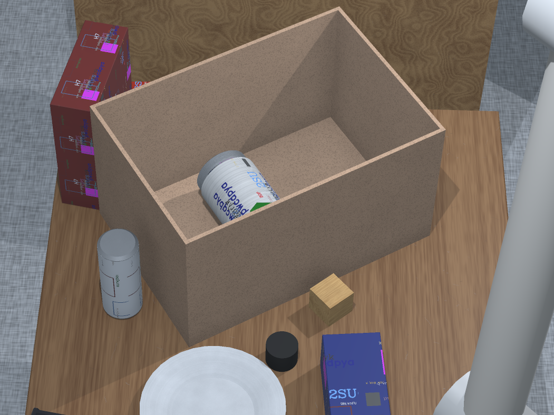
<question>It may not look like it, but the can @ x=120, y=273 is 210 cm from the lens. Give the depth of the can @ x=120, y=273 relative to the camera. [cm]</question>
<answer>210 cm</answer>
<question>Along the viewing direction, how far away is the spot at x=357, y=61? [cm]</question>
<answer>226 cm</answer>
